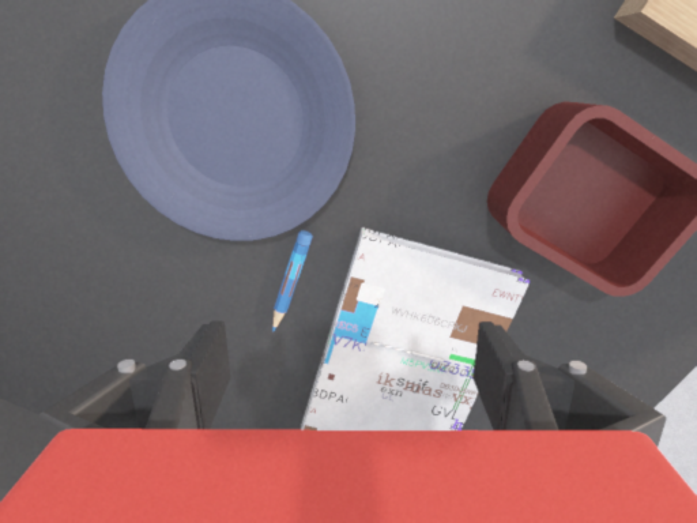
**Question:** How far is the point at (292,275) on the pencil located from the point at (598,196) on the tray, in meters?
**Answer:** Approx. 0.244 m.

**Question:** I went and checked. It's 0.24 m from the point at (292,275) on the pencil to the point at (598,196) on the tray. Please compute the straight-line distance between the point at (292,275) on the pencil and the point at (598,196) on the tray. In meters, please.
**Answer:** 0.24 m.

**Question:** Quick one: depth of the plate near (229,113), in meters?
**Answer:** Approx. 0.328 m.

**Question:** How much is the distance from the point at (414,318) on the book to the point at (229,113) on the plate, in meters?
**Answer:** Approx. 0.206 m.

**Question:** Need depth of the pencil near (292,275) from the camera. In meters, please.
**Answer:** Approx. 0.367 m.

